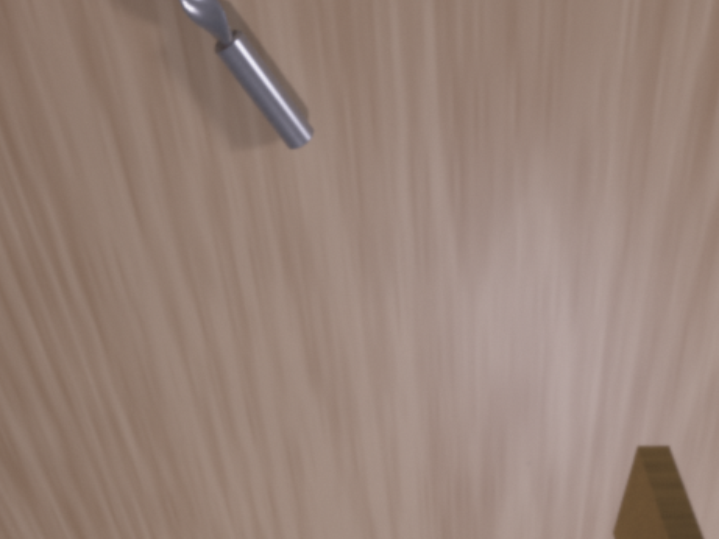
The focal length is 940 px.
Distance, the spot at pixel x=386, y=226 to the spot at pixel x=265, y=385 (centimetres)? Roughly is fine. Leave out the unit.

7

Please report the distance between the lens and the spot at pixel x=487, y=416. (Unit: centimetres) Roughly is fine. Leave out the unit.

30

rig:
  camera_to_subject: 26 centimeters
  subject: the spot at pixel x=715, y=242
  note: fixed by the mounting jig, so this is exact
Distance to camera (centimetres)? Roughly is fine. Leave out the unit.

26

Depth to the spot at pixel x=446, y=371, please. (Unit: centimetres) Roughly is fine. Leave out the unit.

29

